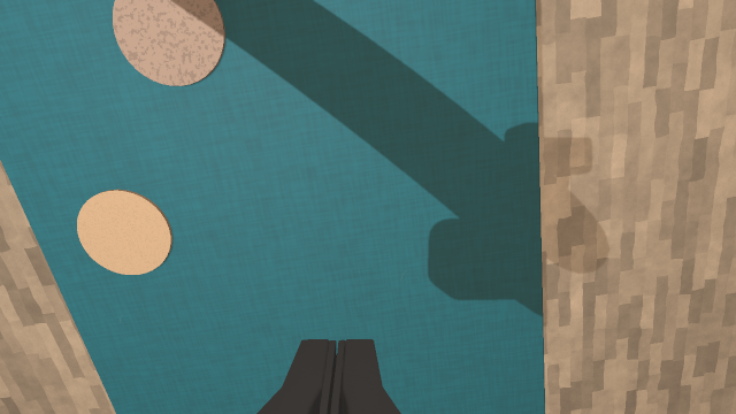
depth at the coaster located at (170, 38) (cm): 36.1
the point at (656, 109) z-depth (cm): 101.8
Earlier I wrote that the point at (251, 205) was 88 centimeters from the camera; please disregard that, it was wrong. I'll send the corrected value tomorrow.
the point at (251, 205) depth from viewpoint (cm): 41.6
